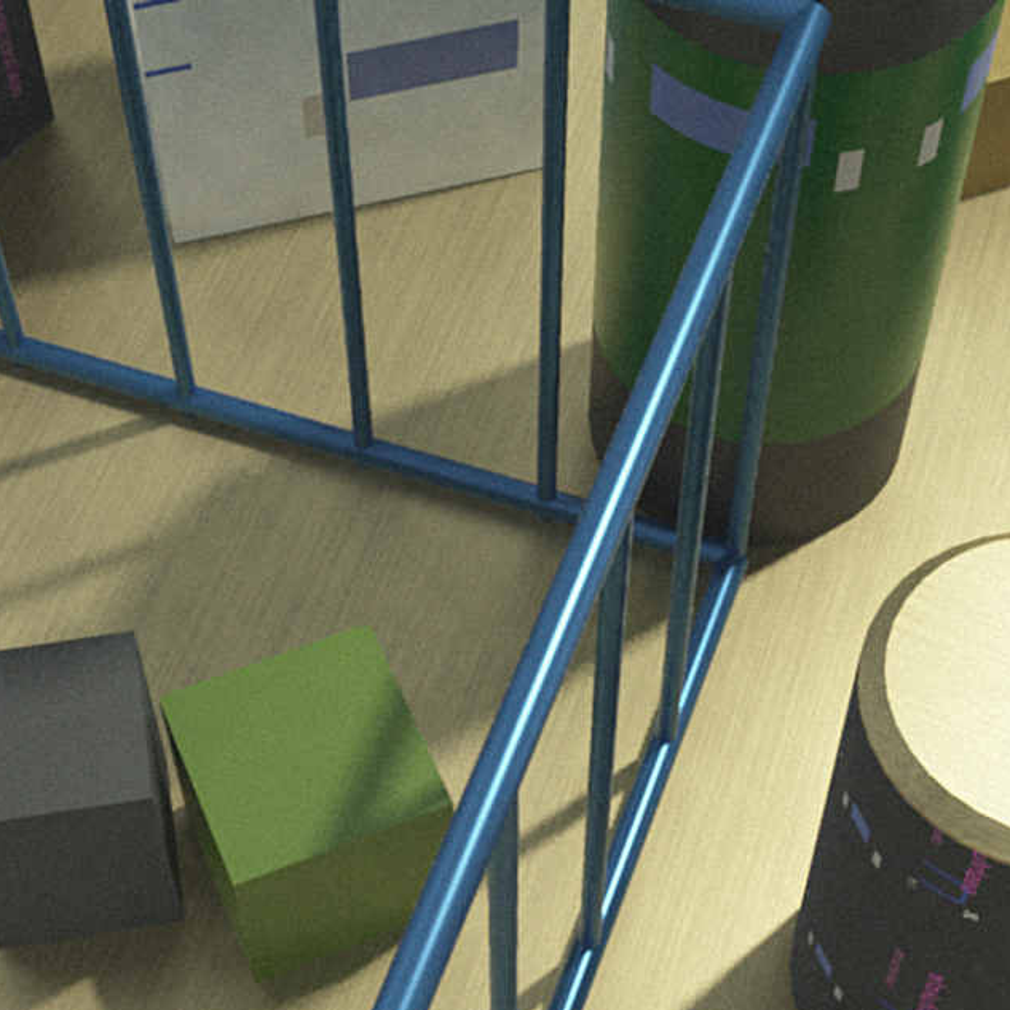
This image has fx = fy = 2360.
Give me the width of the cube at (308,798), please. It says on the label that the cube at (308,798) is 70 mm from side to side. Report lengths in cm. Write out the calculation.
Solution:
Actual span = 7.0 cm (given)
No estimate is needed, so the answer is 7.0 cm.
